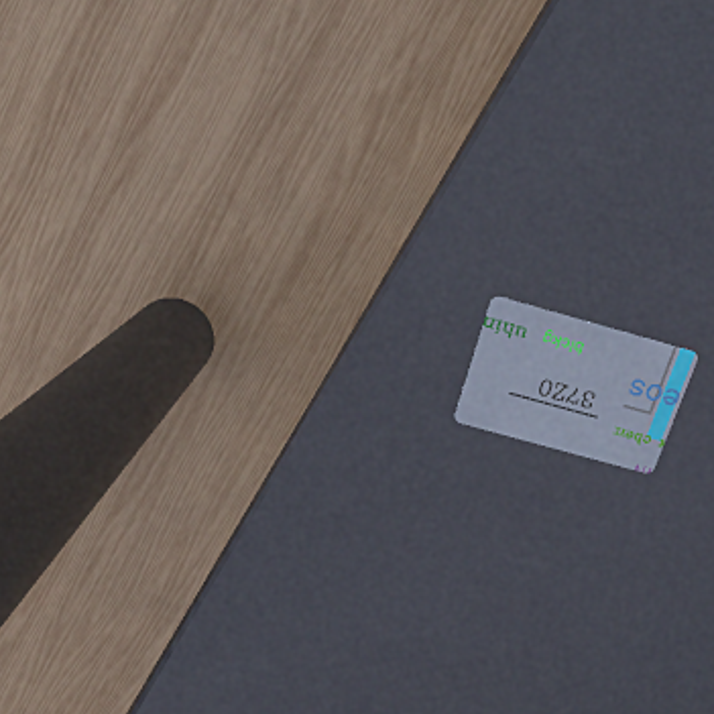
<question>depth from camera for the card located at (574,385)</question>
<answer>About 37.2 centimetres</answer>
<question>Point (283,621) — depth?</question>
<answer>About 40.8 centimetres</answer>
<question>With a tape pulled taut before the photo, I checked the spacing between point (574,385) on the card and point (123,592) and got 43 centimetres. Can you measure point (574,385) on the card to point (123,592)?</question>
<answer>43 centimetres</answer>
